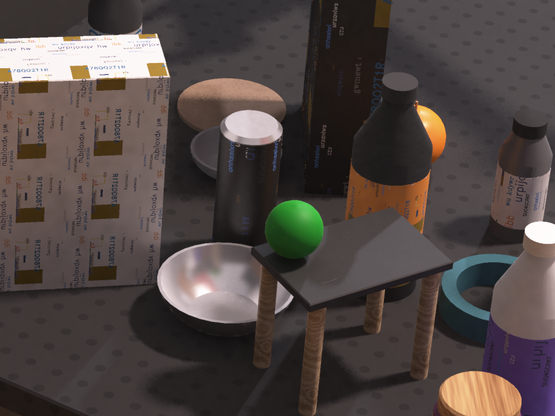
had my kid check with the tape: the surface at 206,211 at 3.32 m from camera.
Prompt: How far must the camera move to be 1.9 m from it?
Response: 1.42 m

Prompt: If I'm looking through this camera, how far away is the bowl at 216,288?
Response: 3.17 m

